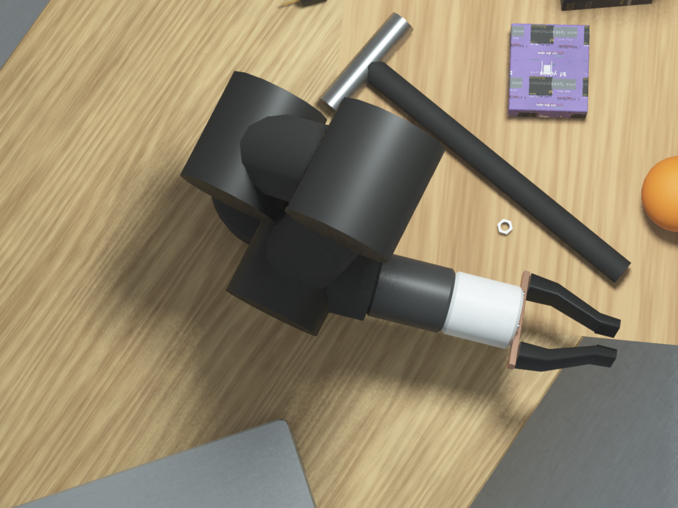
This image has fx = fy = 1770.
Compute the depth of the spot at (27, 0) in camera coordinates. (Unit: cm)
258
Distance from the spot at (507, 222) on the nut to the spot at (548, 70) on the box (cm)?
15
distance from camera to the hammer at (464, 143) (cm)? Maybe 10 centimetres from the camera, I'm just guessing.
168
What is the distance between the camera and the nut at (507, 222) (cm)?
168
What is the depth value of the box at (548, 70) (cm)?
168
